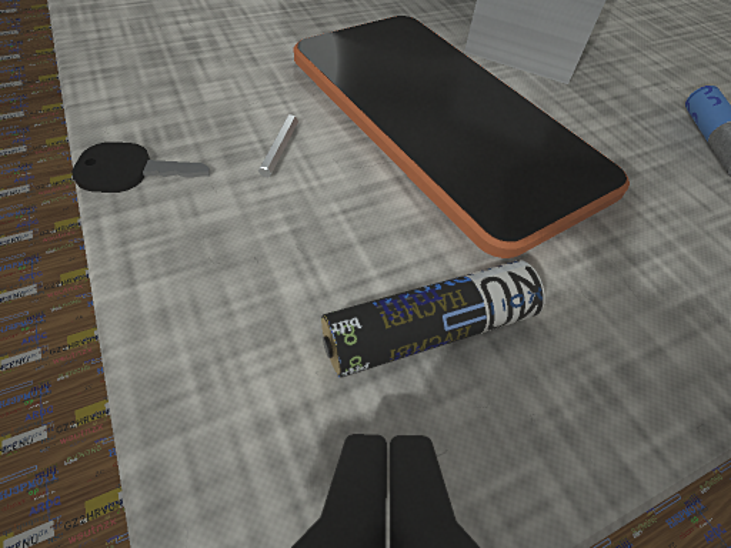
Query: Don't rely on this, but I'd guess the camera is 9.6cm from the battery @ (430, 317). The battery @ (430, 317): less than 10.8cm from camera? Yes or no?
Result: no
